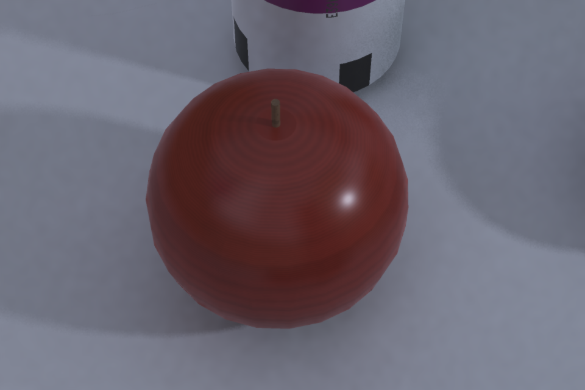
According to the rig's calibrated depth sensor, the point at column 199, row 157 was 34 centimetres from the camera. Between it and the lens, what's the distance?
34 centimetres
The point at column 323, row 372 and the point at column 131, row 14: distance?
about 17.8 centimetres
